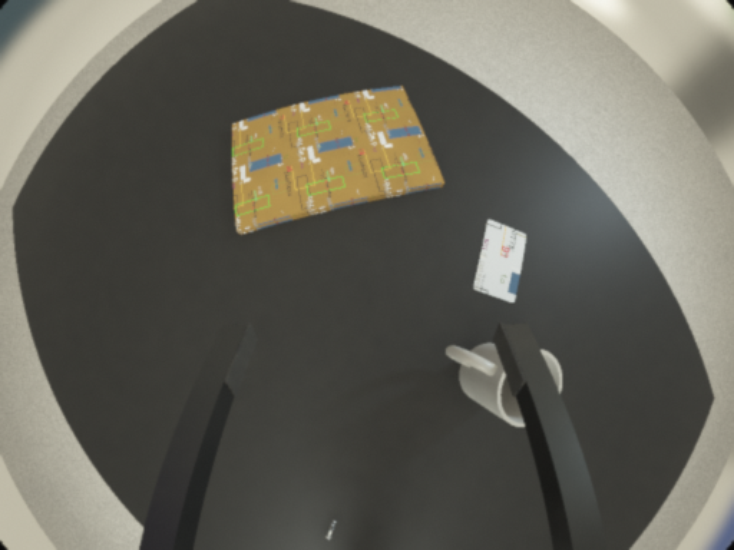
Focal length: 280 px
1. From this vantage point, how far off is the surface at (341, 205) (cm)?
30
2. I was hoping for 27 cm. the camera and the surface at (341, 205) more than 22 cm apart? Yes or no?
Yes.
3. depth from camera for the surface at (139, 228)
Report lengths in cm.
30
